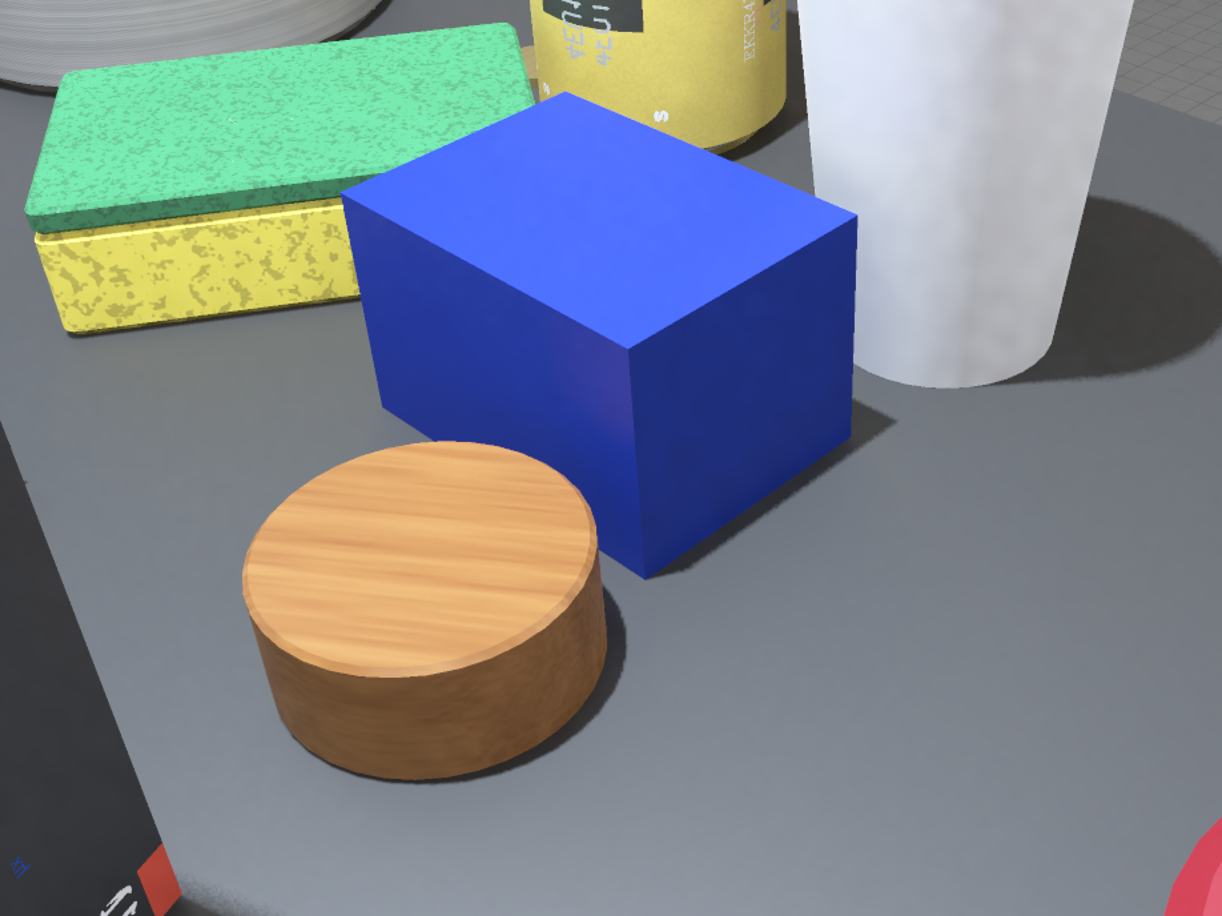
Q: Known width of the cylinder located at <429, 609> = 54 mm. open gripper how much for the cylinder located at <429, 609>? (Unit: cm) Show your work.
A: Real span = 5.4 cm (given)
Answer: 5.4 cm
